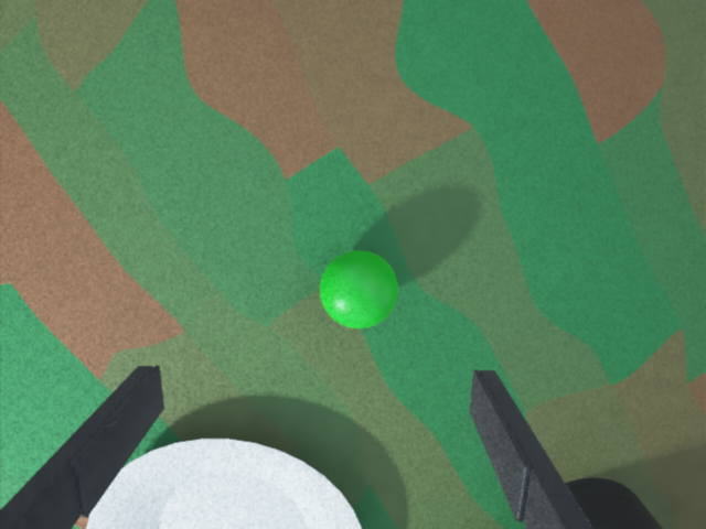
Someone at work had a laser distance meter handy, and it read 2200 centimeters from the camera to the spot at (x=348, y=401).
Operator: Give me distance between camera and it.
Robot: 2200 centimeters can't be right. It looks like about 26.4 centimeters.
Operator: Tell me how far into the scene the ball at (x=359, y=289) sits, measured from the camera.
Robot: 20.3 centimeters
